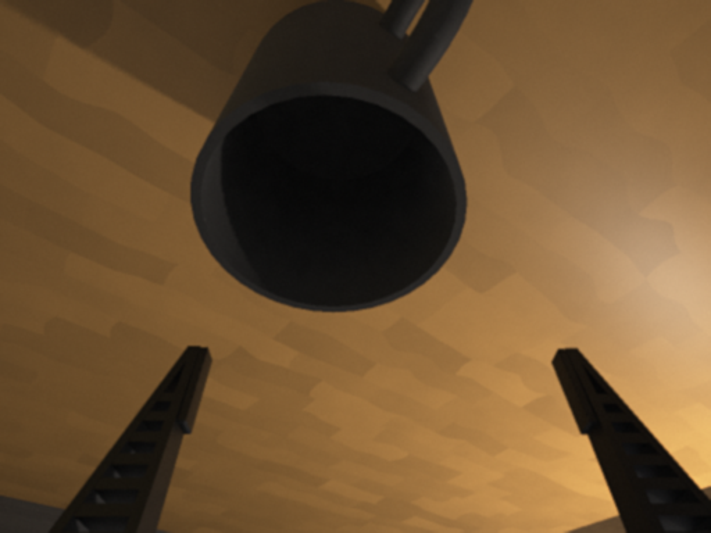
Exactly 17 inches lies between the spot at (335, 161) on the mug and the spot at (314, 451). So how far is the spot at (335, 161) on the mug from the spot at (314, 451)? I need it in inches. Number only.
17
